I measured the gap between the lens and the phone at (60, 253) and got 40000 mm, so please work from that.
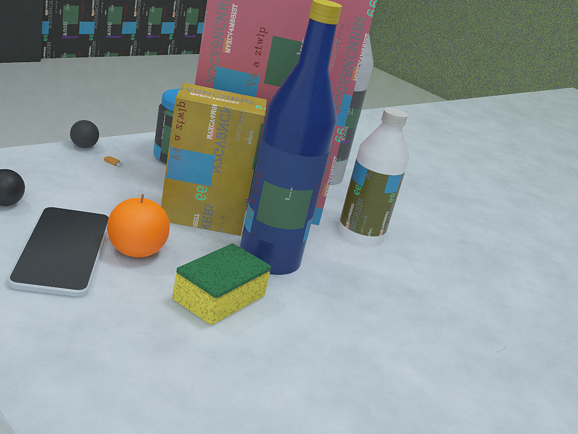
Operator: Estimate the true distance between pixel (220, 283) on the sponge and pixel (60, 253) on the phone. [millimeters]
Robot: Around 181 mm.
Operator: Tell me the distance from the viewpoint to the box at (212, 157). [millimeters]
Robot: The camera is 804 mm from the box at (212, 157).
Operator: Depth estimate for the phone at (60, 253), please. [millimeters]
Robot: I think there's been a mix-up: it looks like 726 mm, not 40000 mm.
